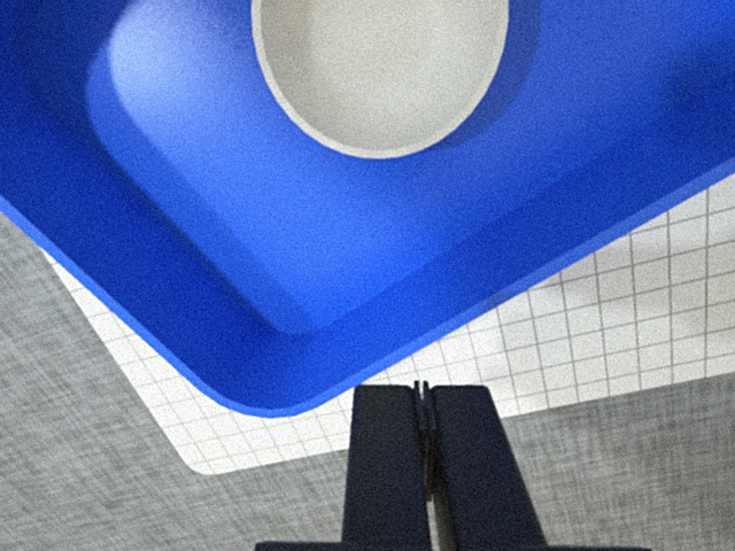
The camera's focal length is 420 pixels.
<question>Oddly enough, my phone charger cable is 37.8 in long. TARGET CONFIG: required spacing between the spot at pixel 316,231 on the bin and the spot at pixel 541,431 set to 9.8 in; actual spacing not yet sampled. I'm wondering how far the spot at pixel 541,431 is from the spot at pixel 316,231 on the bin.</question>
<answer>about 7.1 in</answer>
